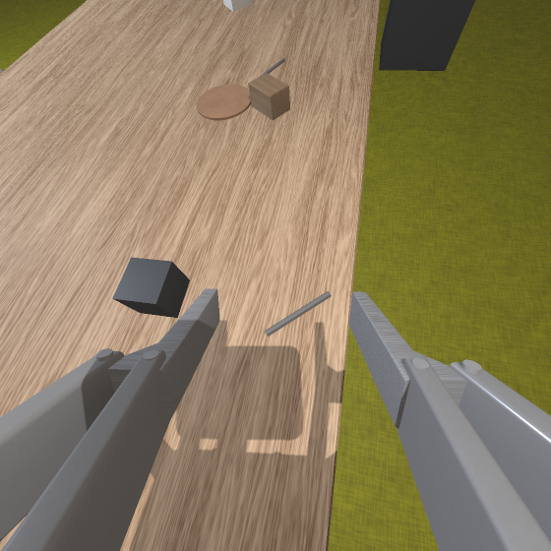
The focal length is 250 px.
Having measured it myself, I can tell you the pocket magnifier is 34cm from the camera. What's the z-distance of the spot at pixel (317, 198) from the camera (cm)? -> 32.6
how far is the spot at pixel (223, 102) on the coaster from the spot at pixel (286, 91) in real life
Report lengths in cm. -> 11.8
